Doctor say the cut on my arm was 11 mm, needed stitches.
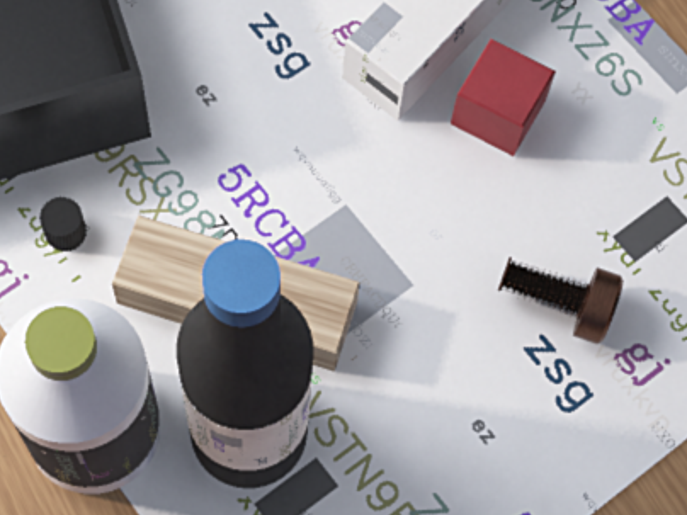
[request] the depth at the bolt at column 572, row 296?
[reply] 843 mm
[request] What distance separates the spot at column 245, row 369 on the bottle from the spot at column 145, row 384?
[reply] 85 mm
